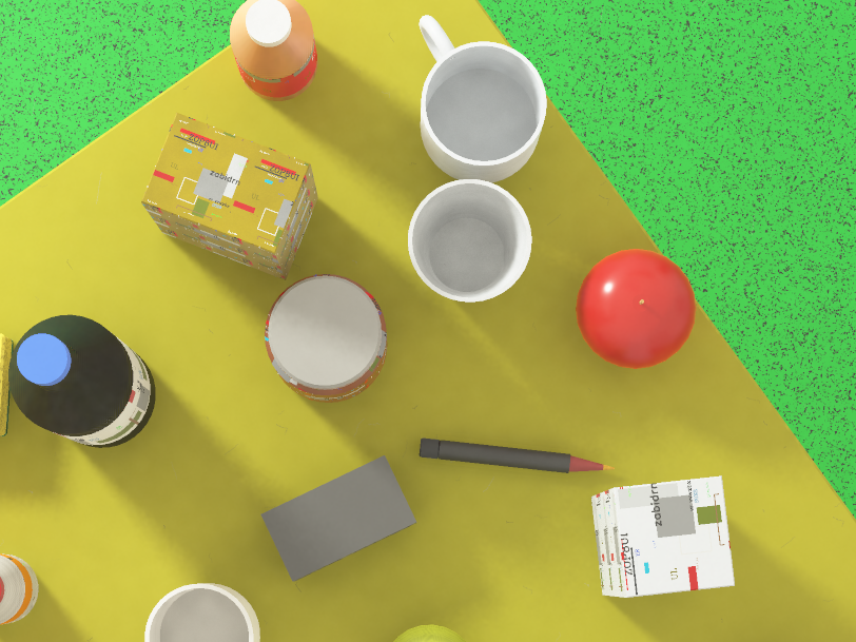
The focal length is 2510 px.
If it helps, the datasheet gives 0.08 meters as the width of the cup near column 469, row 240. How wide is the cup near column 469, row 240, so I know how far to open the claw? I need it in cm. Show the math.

Actual span = 8.0 cm (your figure)
So the width is 8.0 cm.
